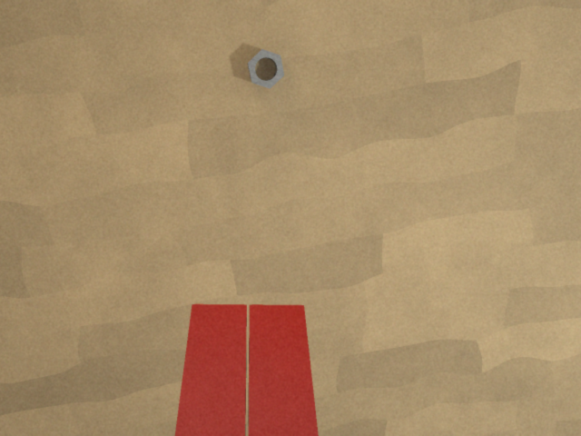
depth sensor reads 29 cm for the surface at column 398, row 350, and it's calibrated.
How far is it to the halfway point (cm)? 14.5 cm
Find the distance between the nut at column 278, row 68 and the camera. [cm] 21.9 cm
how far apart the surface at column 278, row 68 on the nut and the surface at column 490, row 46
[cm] 11.2 cm
